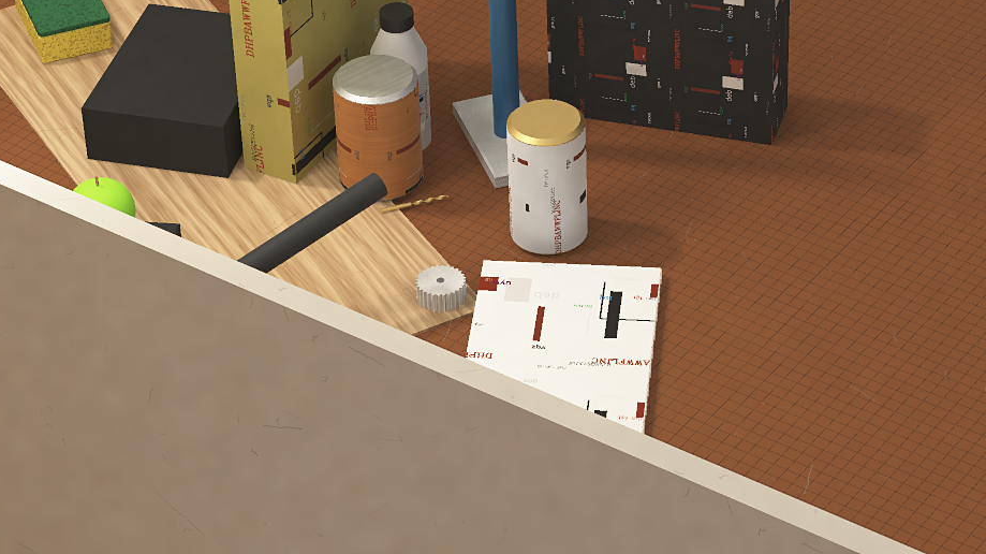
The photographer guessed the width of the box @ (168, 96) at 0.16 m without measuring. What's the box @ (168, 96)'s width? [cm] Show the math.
Depth ≈ 294.4 cm
Edges: (100, 79), (237, 97)
Span in the image = √((237 − 100)² + (97 − 79)²) = 138 px
Focal length ≈ 3310 px
Real span = depth × span in the image ÷ focal length = 294.4 × 138 ÷ 3310 = 12.3 cm
